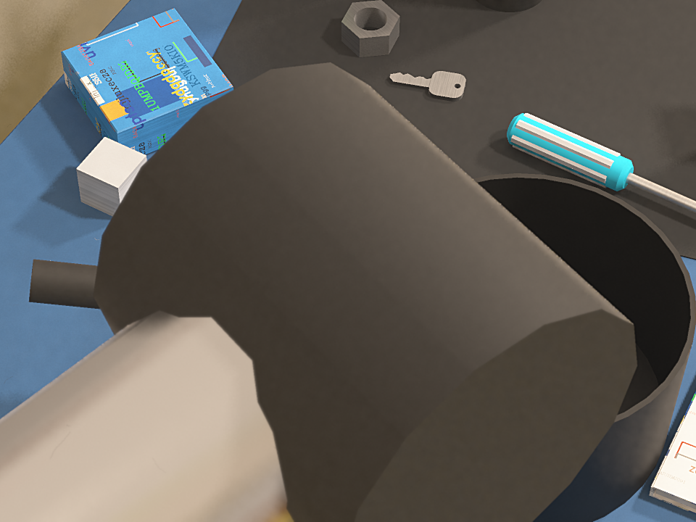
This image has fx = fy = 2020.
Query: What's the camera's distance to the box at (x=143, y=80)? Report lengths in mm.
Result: 1213 mm.
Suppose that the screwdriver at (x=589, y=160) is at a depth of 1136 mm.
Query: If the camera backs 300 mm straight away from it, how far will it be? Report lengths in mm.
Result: 1436 mm.
